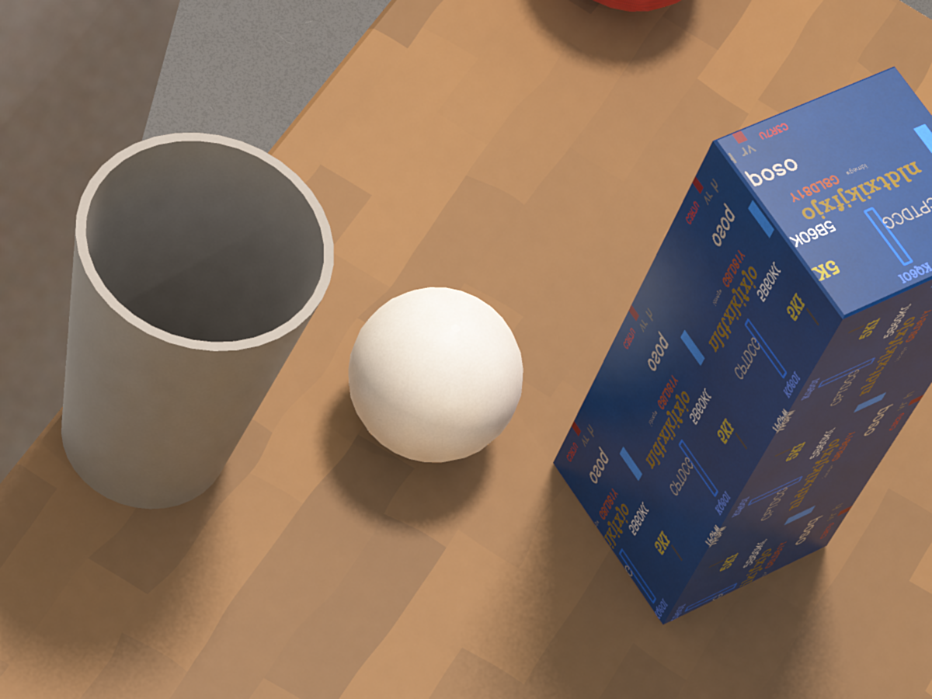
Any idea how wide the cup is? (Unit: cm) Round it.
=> Looks like 7 cm.
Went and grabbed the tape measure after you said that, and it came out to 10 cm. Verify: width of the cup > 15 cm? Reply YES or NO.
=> NO
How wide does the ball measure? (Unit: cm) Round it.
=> 8 cm
